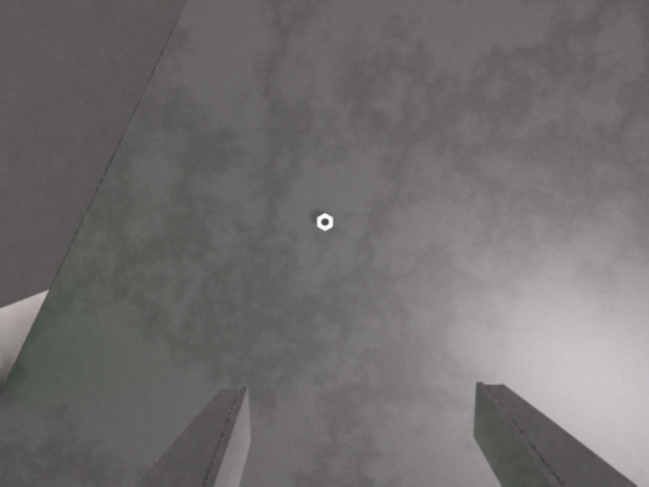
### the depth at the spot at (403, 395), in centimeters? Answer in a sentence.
That's 41 cm.

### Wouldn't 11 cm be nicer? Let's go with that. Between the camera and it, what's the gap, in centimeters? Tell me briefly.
Approximately 41 cm.

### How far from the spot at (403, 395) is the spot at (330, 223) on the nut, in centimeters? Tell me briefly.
Straight line: 18 cm.

